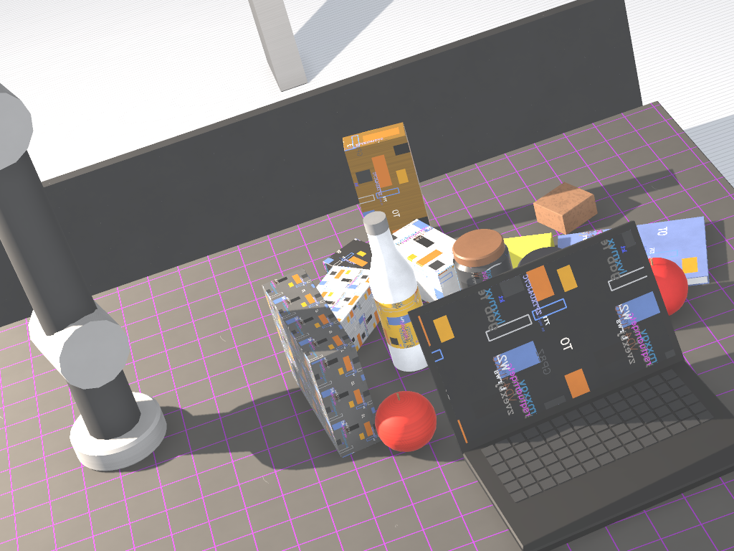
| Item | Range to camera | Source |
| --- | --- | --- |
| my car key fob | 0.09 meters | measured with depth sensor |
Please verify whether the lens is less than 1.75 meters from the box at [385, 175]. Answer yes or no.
no
